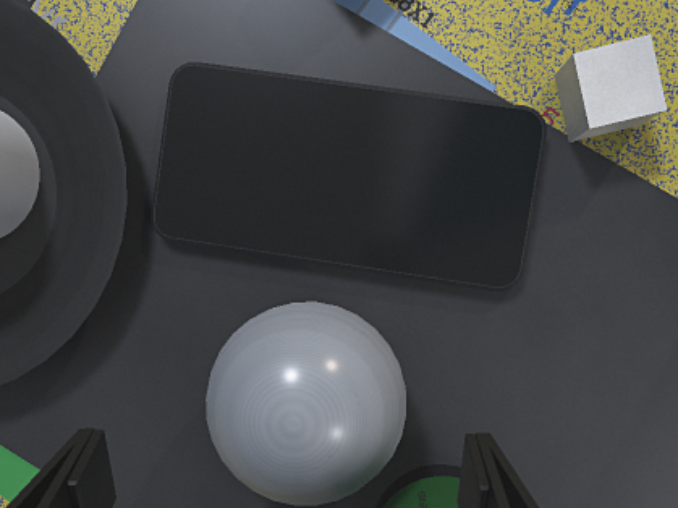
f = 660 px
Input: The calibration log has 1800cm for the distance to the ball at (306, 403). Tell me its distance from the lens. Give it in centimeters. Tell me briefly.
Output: I think there's been a mix-up: it looks like 19.6cm, not 1800cm.
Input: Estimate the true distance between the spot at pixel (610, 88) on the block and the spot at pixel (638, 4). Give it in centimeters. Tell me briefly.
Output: The distance is about 5.1cm.
